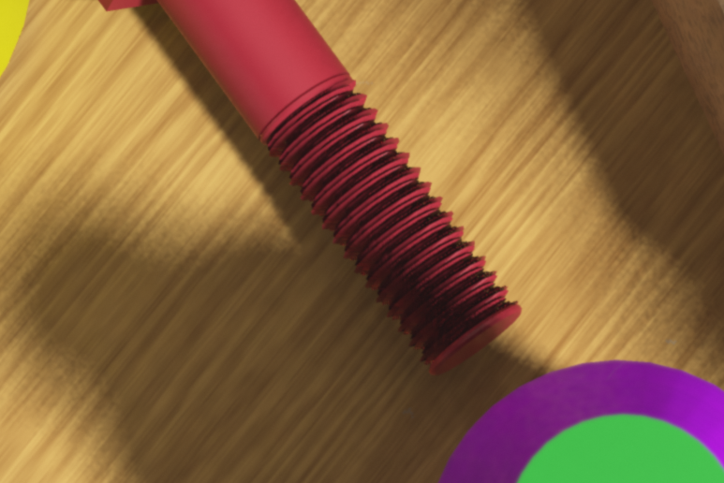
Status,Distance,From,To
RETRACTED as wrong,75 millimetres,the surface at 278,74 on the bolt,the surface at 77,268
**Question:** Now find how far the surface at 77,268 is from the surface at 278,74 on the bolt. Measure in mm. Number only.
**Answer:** 54

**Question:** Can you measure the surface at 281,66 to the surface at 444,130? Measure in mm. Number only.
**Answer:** 37

